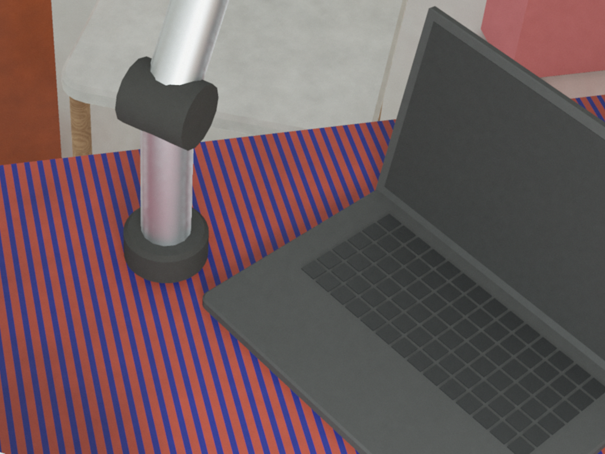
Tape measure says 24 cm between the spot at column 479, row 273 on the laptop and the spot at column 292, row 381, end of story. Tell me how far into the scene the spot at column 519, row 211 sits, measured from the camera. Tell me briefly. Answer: 133.8 cm.
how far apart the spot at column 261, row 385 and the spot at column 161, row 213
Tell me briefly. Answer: I get 19 cm.
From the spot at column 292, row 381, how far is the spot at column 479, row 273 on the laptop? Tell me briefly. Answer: I get 24 cm.
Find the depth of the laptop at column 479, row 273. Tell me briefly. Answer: That's 140.1 cm.
